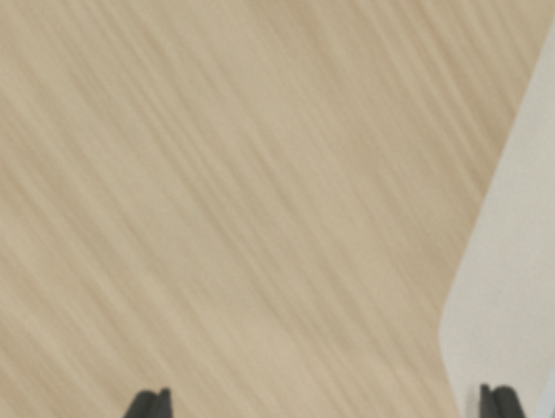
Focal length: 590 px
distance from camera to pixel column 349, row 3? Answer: About 193 millimeters.
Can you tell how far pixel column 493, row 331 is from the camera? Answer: About 174 millimeters.
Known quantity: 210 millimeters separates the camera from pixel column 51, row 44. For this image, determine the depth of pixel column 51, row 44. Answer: 210 millimeters.
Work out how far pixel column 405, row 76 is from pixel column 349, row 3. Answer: About 32 millimeters.
